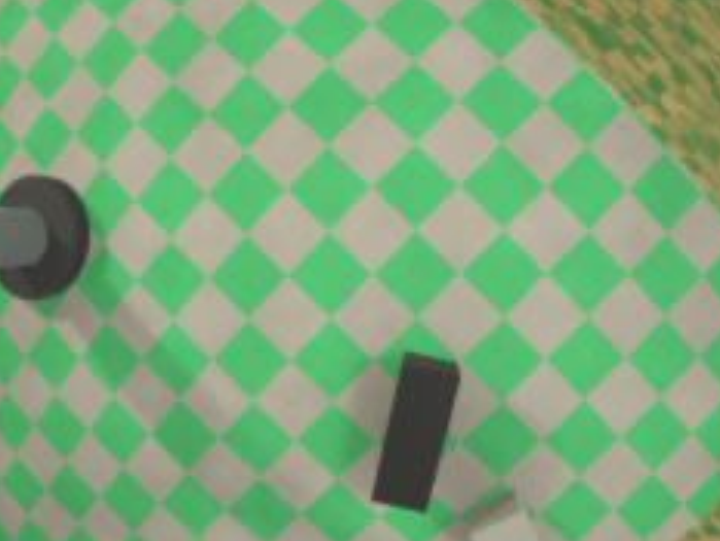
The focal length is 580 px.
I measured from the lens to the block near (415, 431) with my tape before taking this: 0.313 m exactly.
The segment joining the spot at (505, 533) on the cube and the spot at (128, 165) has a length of 0.347 m.
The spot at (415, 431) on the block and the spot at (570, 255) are 0.145 m apart.
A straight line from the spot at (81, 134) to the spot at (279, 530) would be 0.316 m long.
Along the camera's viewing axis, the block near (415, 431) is 0.313 m out.
